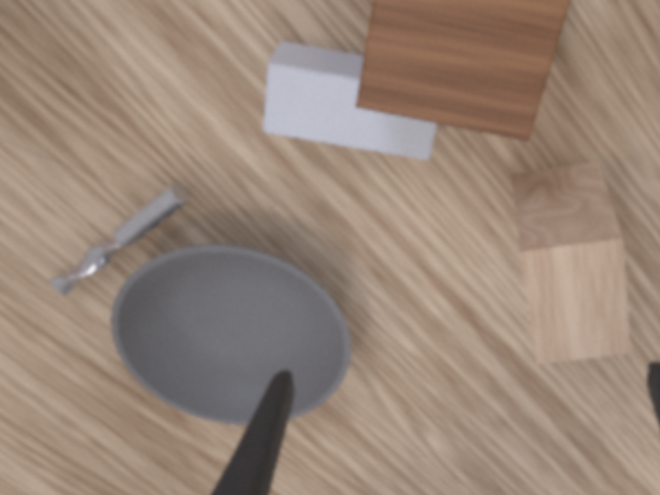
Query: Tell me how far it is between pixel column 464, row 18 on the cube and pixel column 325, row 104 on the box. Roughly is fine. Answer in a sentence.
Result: Taking depth into account, pixel column 464, row 18 on the cube and pixel column 325, row 104 on the box are 3 inches apart.
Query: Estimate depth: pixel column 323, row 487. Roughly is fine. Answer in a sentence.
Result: The z-distance from the camera to pixel column 323, row 487 is 18 inches.
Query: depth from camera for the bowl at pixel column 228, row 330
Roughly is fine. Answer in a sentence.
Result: The range from the camera to the bowl at pixel column 228, row 330 is 15 inches.
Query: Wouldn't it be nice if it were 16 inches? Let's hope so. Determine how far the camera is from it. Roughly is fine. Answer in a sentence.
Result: The depth of the bowl at pixel column 228, row 330 is 15 inches.
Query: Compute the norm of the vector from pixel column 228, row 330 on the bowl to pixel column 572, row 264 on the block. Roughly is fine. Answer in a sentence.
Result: A straight line from pixel column 228, row 330 on the bowl to pixel column 572, row 264 on the block would be 7 inches long.
